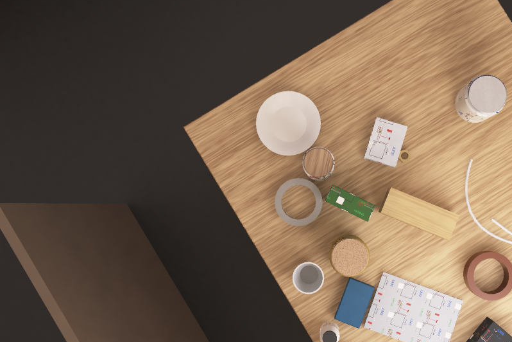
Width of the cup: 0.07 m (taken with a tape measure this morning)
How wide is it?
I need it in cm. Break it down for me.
True size: about 7.0 cm (given)
Answer: 7.0 cm
